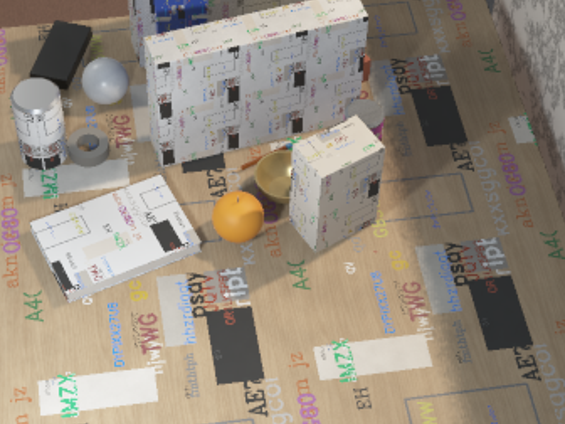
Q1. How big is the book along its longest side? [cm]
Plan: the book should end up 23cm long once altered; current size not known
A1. roughly 19cm

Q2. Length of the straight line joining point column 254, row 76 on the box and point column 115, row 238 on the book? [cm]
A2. roughly 28cm

